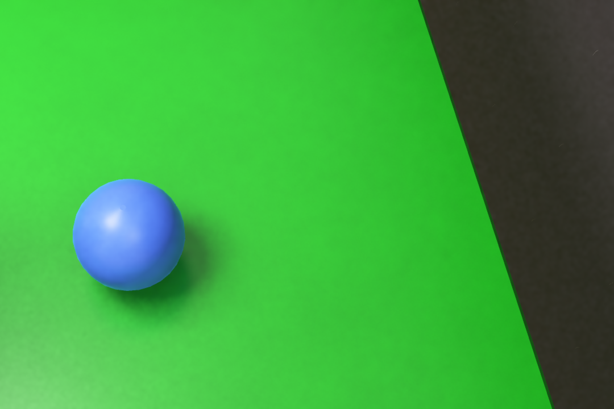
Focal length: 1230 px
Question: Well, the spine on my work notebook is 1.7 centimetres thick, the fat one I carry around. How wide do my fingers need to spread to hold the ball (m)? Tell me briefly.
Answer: Roughly 0.055 metres.

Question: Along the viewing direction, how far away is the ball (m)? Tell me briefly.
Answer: Looks like 0.595 metres.

